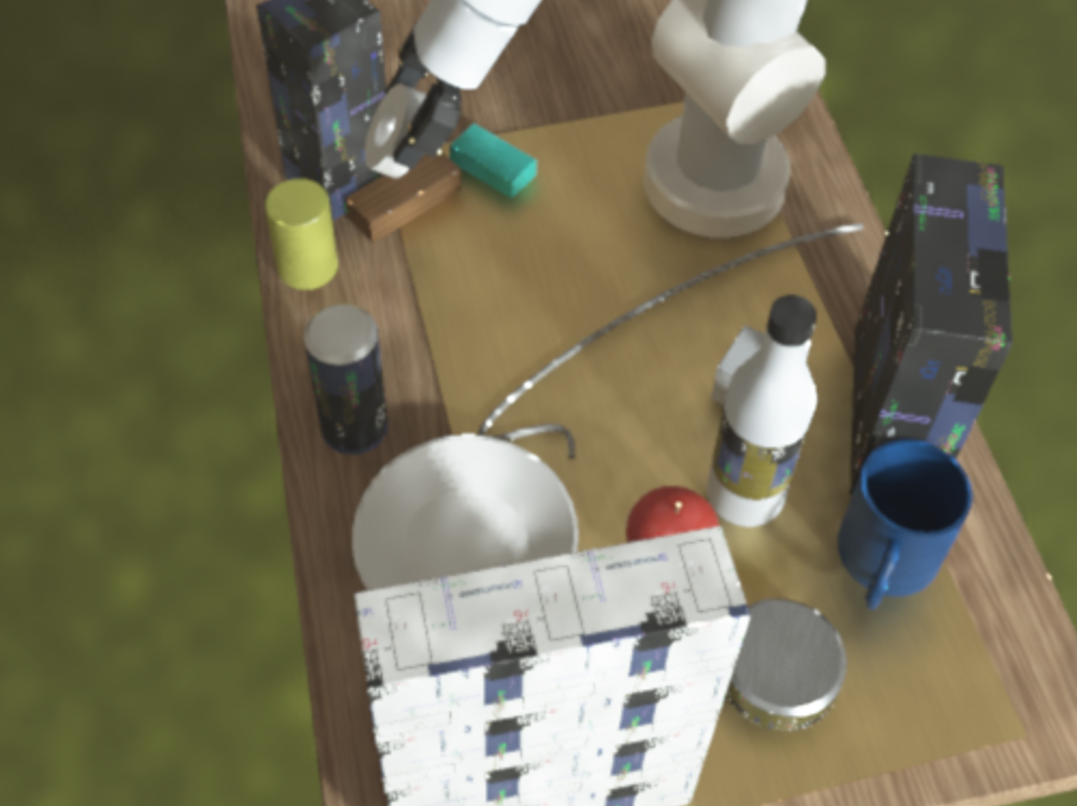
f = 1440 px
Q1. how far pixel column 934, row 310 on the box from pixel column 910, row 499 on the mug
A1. Approximately 0.202 metres.

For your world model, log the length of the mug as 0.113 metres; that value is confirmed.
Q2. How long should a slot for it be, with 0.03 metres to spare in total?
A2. It works out to 0.143 metres.

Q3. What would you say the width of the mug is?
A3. 0.072 metres

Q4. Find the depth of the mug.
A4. The camera is 1.083 metres from the mug.

